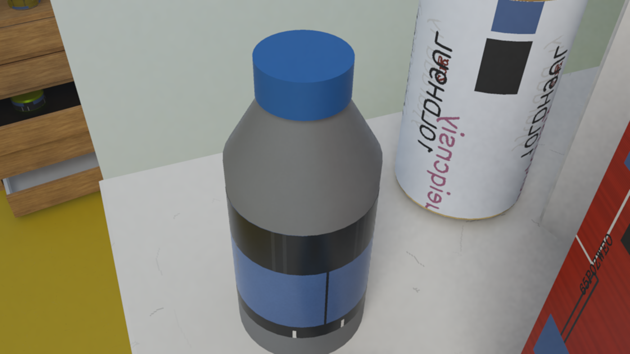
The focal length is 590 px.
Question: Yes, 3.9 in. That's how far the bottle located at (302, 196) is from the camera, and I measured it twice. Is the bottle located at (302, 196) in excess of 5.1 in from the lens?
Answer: no

